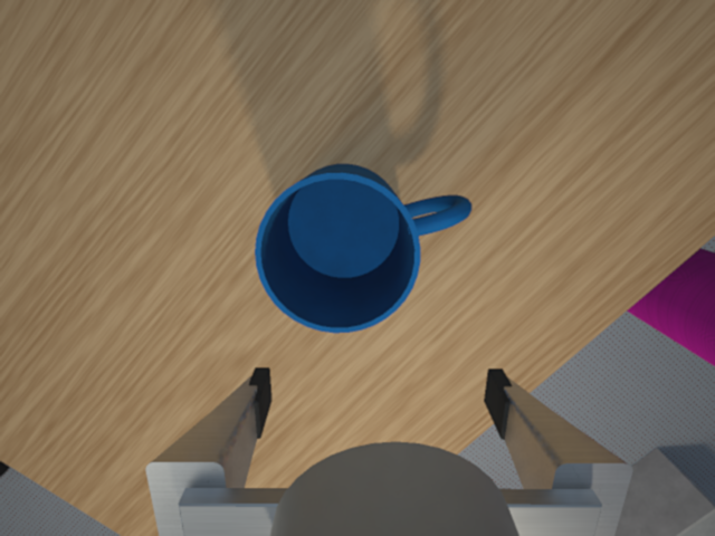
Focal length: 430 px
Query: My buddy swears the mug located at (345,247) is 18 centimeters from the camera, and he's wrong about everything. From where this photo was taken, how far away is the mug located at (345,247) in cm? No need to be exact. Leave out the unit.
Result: 30
